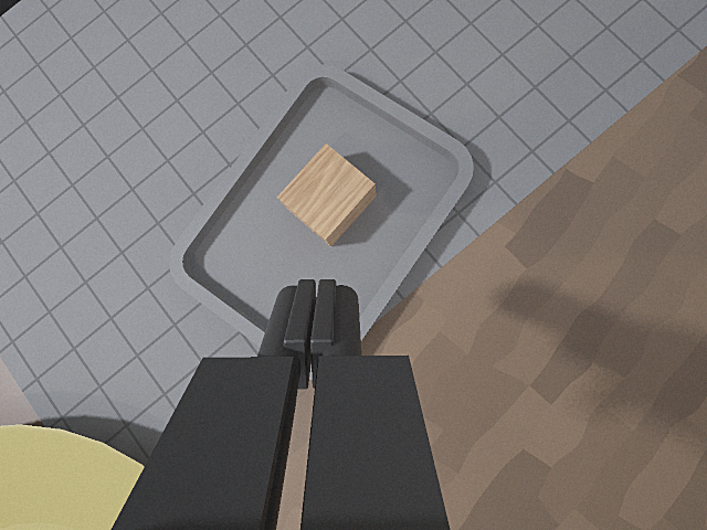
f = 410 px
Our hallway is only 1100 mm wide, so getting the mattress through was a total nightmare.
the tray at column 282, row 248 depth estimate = 239 mm
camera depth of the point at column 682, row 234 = 226 mm
